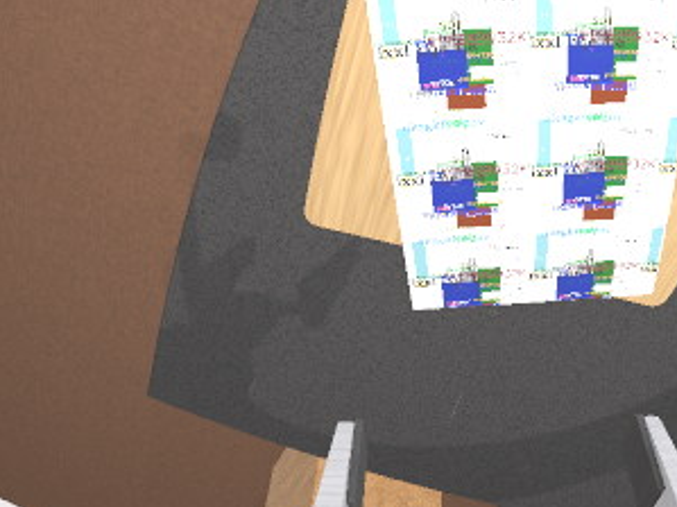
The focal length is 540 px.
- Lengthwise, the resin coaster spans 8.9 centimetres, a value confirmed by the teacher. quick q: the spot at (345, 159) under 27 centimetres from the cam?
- no
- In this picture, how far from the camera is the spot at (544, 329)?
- Around 45.2 centimetres.
